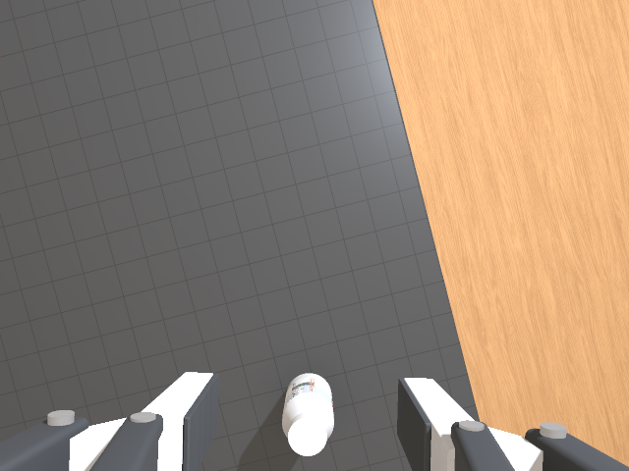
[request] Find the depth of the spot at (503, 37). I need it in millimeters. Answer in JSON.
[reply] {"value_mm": 1181}
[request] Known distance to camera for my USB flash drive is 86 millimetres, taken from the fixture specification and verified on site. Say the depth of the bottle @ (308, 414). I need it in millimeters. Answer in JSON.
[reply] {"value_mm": 448}
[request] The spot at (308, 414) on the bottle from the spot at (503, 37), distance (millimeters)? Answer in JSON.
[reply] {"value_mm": 996}
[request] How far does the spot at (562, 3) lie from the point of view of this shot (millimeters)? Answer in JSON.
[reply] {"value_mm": 1179}
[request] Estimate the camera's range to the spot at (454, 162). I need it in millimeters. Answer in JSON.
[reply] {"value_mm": 1190}
